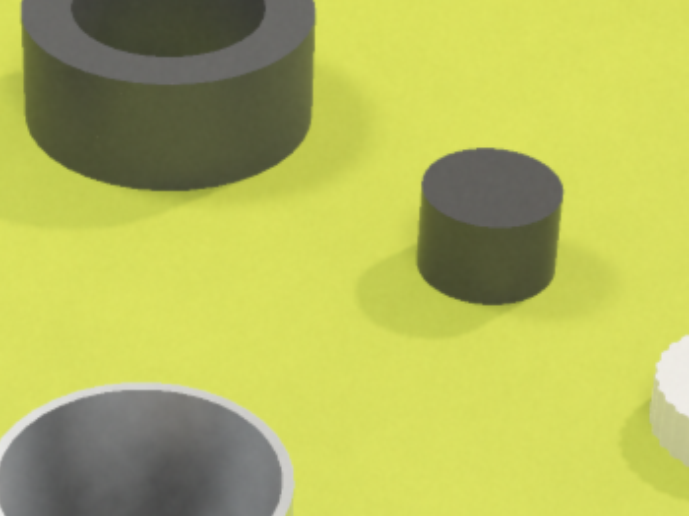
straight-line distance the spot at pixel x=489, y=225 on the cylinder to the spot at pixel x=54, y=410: 0.26 m
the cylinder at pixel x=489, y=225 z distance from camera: 0.91 m
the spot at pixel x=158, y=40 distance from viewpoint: 1.05 m
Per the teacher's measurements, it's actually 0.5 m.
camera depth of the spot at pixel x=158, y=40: 0.5 m
